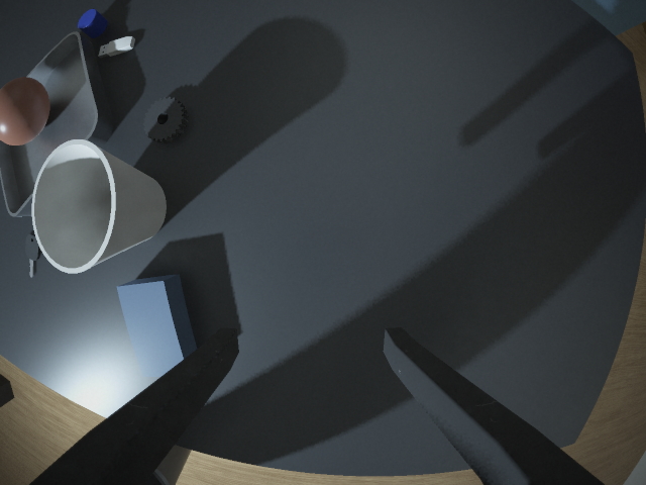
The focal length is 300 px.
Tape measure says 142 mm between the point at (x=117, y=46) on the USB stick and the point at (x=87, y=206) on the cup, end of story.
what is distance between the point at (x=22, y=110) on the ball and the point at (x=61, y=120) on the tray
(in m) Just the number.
0.046

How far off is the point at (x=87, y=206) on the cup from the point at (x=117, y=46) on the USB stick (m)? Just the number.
0.142

